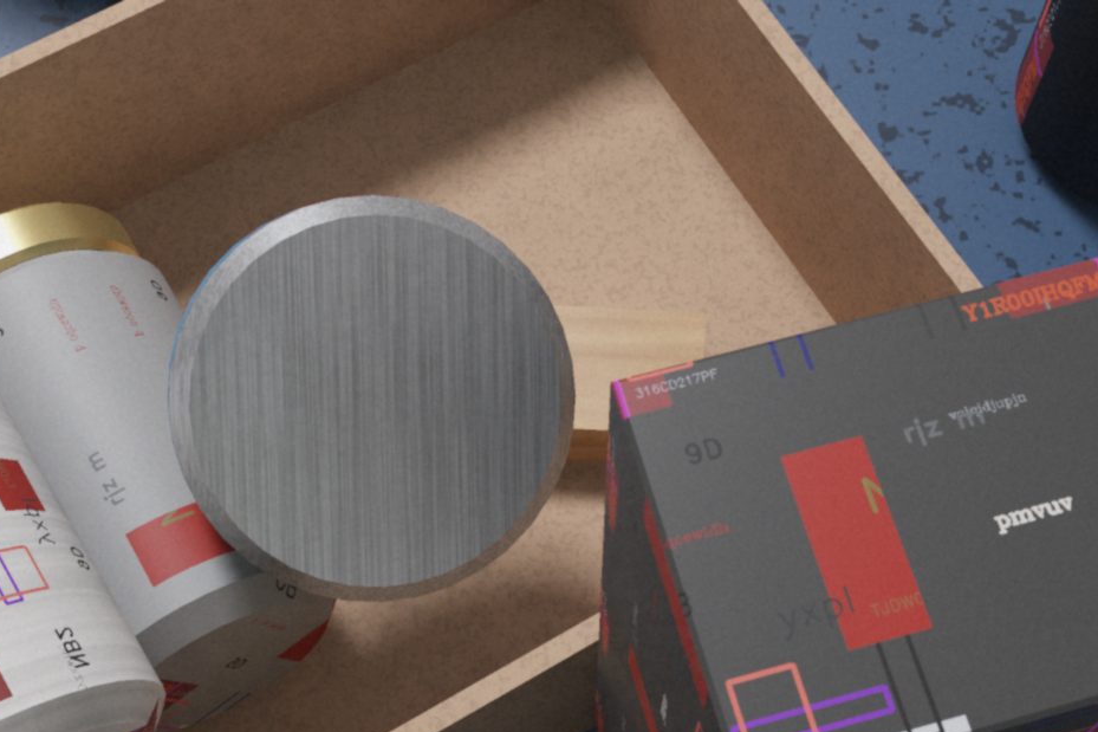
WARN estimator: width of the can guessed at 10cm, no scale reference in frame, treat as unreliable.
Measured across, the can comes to 8.4cm.
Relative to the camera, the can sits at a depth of 36.3cm.
